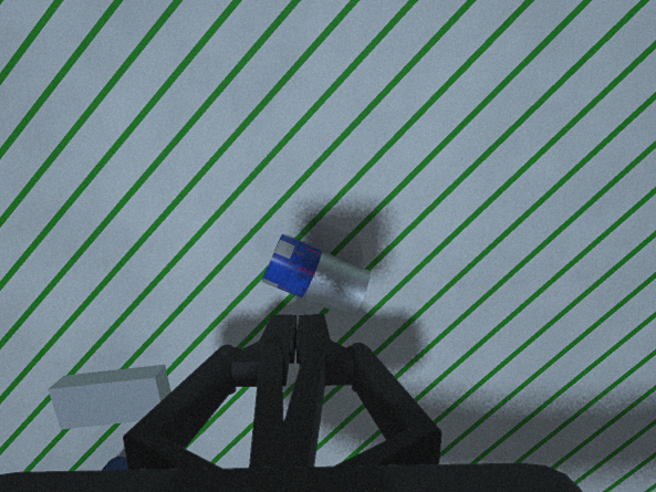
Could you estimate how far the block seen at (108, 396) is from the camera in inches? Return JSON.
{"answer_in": 10.1}

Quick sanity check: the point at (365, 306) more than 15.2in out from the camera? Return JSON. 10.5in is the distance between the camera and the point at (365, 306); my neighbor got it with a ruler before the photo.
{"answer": false}

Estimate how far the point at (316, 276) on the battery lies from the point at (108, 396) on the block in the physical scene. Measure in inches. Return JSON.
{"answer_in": 6.6}

